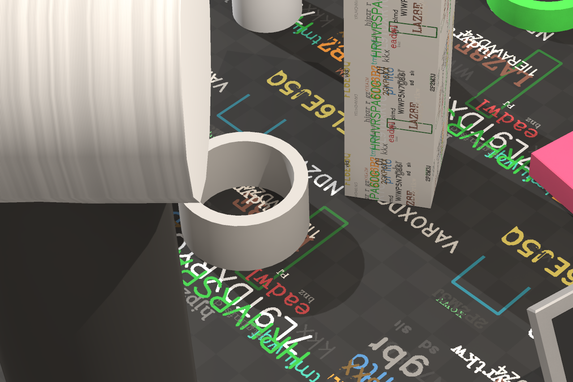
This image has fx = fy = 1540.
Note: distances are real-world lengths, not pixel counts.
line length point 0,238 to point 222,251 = 568 millimeters.
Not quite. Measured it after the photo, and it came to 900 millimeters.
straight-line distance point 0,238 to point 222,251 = 900 millimeters.
